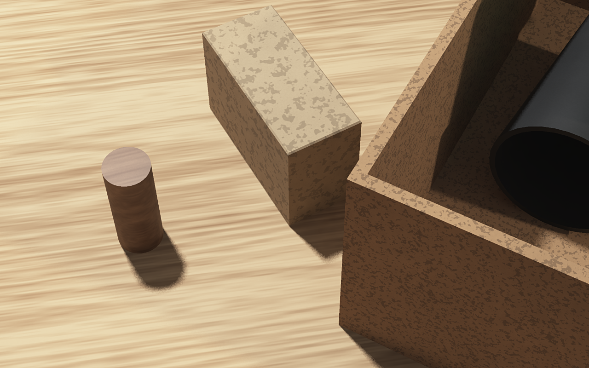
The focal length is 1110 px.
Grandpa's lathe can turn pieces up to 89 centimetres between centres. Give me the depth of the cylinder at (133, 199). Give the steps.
True size: about 2.2 cm
Edge pixels: (110, 204), (156, 195)
Size in the image = sqrt((156 - 110)^2 + (204 - 195)^2) = 47 px
Depth = focal length * true size / size in the image = 1110 * 2.2 / 47 = 52.0 cm
